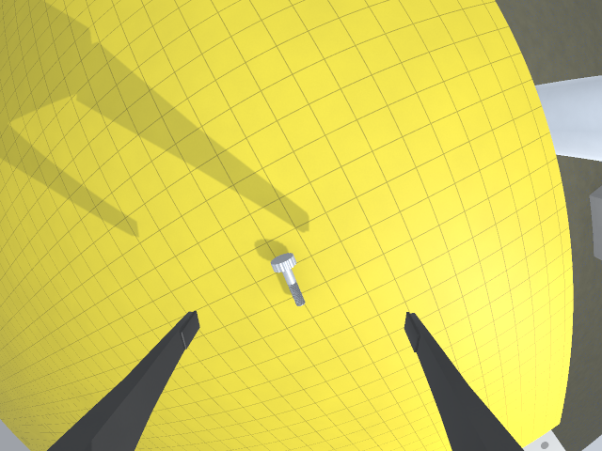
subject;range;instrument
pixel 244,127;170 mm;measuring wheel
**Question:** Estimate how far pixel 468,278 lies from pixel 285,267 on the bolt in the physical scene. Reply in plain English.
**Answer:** A straight line from pixel 285,267 on the bolt to pixel 468,278 would be 134 mm long.

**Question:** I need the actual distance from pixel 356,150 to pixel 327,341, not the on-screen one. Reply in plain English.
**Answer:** The distance from pixel 356,150 to pixel 327,341 is 137 mm.

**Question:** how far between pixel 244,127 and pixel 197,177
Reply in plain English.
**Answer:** In the real scene, pixel 244,127 and pixel 197,177 are separated by 43 mm, point to point.

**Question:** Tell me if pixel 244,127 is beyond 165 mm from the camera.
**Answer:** Yes.

